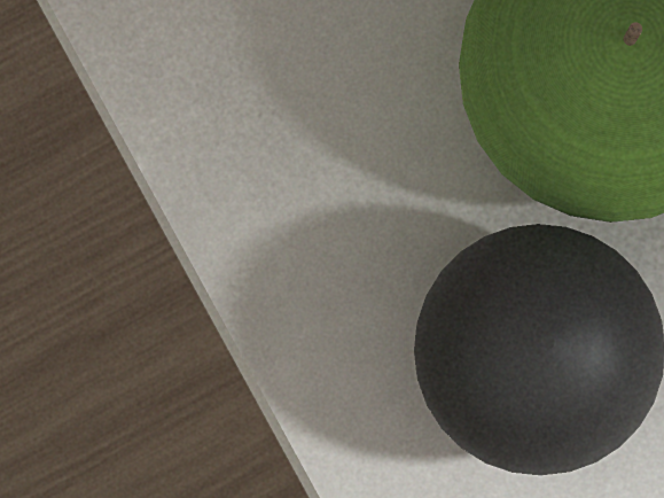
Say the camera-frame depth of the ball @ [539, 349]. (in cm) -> Roughly 45.3 centimetres
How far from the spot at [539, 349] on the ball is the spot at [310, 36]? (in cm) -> Roughly 9.7 centimetres
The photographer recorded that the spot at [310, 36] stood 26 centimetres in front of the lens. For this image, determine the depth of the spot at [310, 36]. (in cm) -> 26 centimetres
